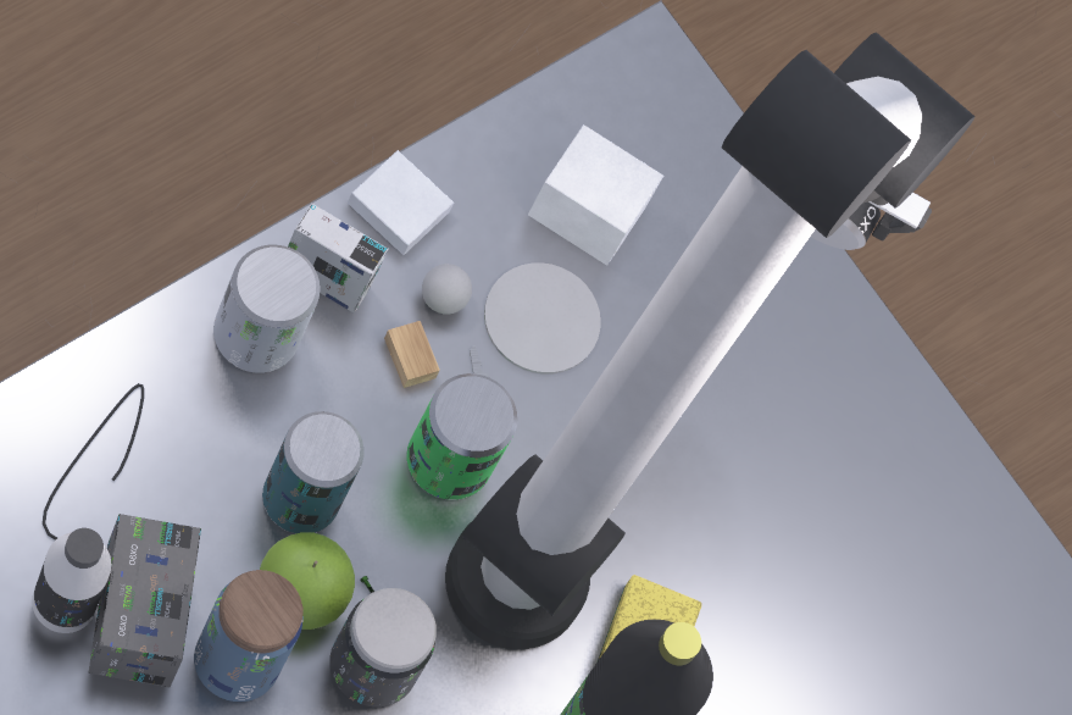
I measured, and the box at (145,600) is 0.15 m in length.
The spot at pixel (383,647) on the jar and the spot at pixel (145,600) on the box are 0.22 m apart.
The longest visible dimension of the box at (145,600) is 0.15 m.
